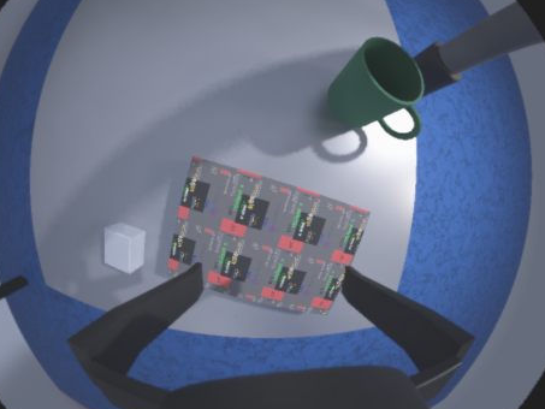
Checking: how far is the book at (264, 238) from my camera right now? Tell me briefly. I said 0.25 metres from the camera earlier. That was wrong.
Around 0.212 metres.

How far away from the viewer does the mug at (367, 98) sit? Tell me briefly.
I'd say 0.16 metres.

